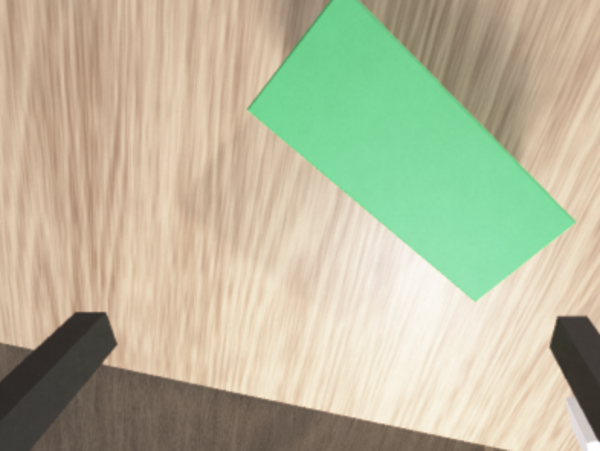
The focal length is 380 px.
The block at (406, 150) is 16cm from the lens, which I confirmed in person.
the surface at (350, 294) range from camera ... 30cm
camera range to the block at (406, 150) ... 16cm
